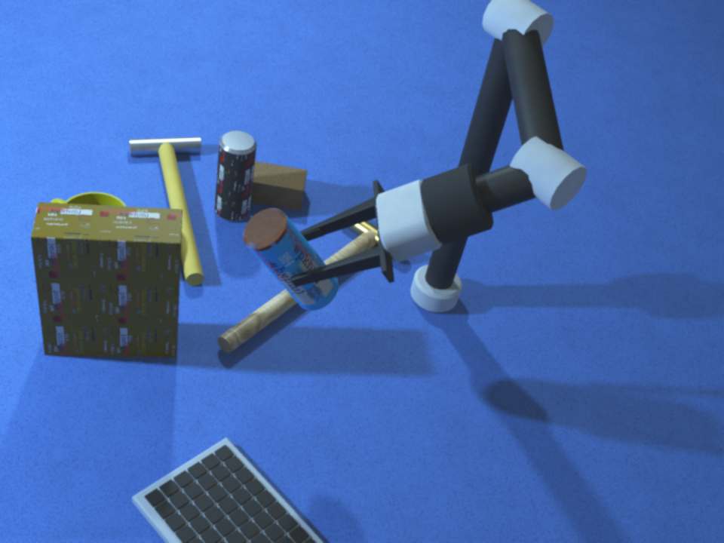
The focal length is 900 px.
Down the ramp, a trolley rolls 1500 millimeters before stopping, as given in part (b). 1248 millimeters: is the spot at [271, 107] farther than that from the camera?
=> yes
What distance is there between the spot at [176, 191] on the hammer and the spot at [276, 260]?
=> 436 millimeters
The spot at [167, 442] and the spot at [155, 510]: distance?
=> 100 millimeters
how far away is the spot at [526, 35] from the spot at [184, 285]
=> 573 millimeters
